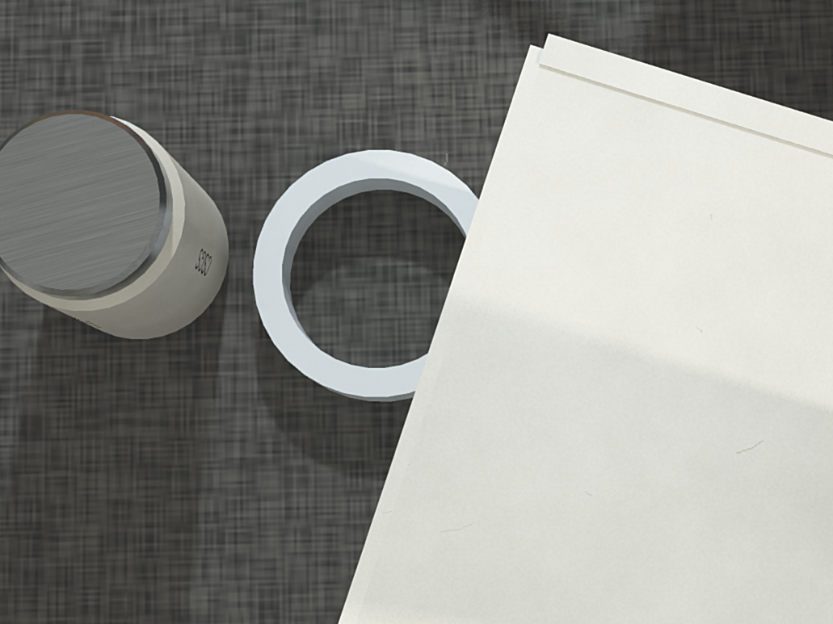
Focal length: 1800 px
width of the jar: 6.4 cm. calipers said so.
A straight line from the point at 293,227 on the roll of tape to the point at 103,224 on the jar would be 10.1 cm long.
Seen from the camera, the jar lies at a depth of 57.7 cm.
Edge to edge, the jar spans 6.4 cm.
